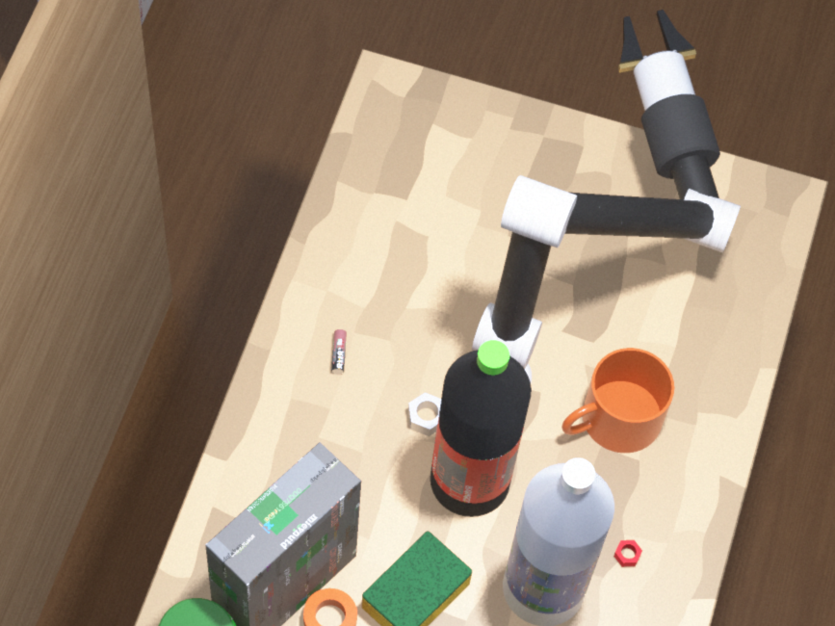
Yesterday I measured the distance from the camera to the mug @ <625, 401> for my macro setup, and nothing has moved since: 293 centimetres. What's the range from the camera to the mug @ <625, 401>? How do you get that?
Distance = 293.0 cm, as given
So the depth is 293.0 cm.
